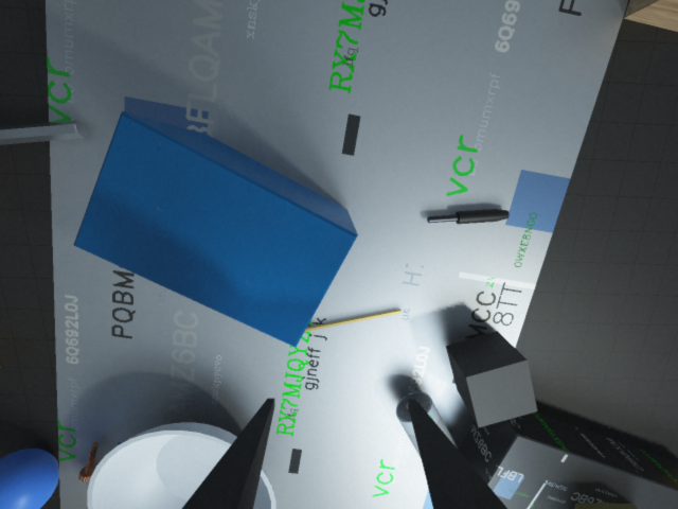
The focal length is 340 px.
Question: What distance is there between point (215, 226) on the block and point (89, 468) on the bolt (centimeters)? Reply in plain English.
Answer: It comes to 23.7 centimeters.

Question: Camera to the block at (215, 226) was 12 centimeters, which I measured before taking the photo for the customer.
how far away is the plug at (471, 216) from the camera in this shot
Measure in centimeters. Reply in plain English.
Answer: The depth is 19.5 centimeters.

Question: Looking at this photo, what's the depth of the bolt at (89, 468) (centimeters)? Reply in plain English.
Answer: The depth is 23.2 centimeters.

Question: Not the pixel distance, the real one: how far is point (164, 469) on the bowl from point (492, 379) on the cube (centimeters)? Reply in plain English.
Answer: It comes to 22.5 centimeters.

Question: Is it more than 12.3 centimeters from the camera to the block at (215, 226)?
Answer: no

